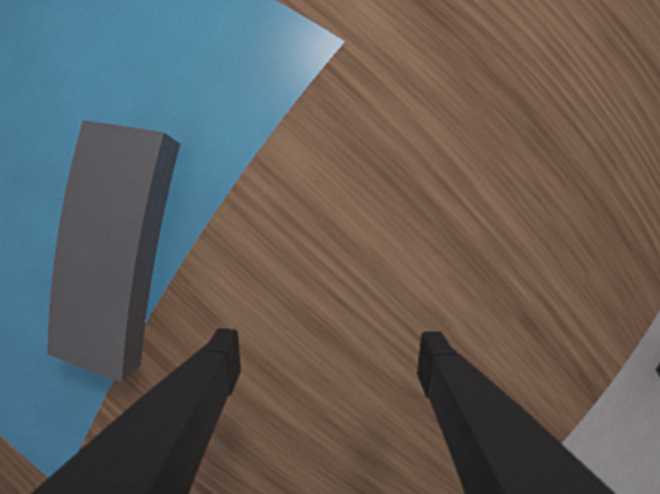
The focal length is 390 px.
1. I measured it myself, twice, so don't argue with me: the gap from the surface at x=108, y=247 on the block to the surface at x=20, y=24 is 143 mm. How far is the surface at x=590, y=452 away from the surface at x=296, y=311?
1081 mm
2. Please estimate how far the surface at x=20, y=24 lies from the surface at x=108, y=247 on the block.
143 mm
